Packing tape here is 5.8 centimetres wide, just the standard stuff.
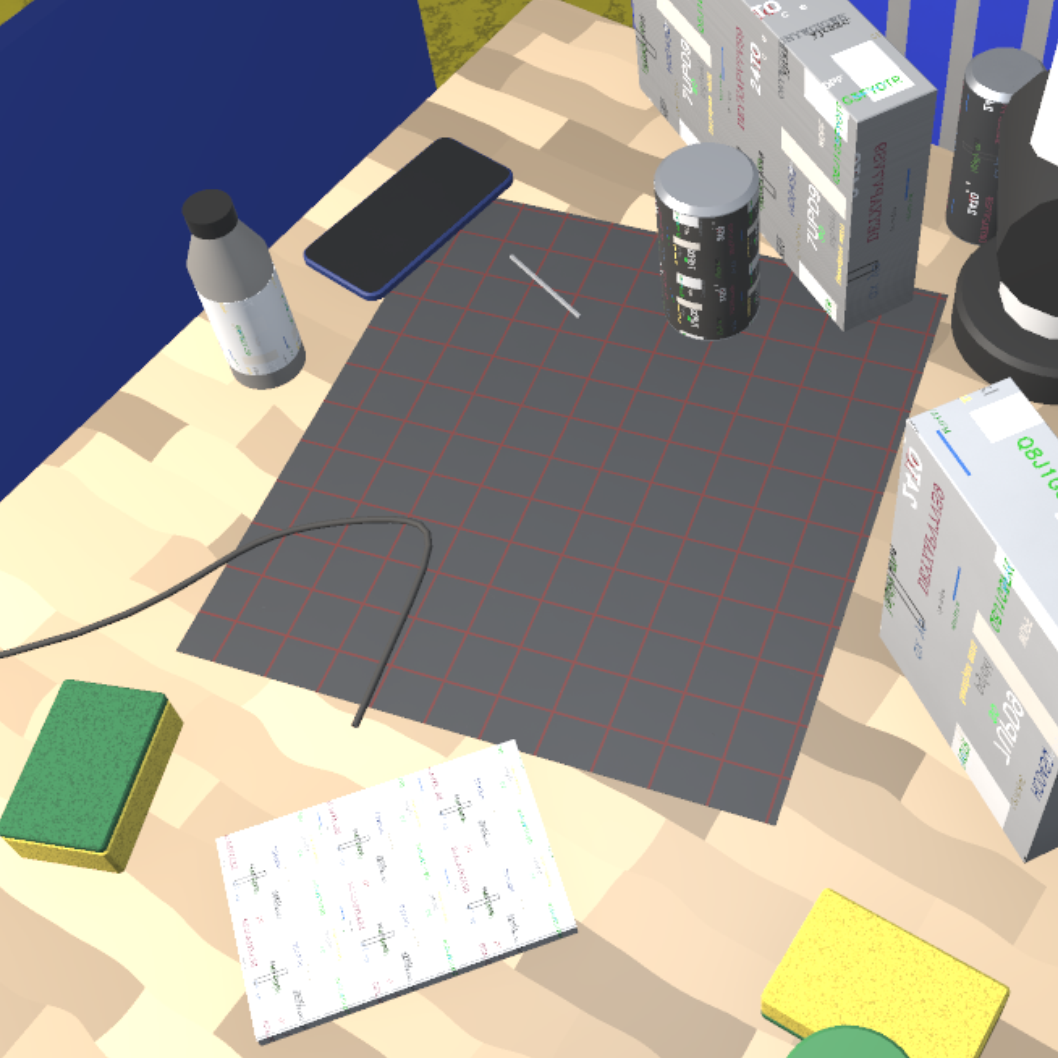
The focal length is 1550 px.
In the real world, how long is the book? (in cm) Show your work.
Depth: about 82.9 cm
Endpoints: (236, 943), (546, 839)
Apparent size = sqrt((546 - 236)^2 + (943 - 839)^2) = 327 px
Physical size = depth * apparent size / focal length = 82.9 * 327 / 1550 = 17.5 cm
